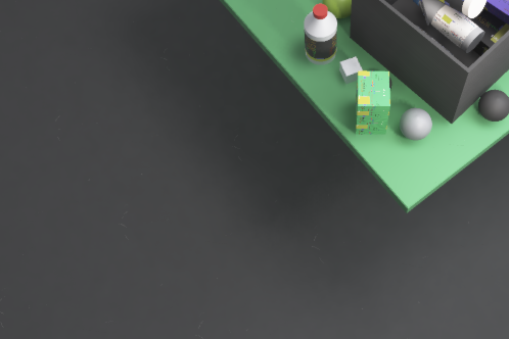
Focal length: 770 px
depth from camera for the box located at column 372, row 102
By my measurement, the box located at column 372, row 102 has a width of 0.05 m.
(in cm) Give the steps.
Actual span ≈ 5.0 cm (given)
Endpoints: (356, 103), (389, 103)
Span in the image = 389 - 356 = 33 px
Distance = focal length · actual span / span in the image = 770 · 5.0 / 33 = 116.7 cm
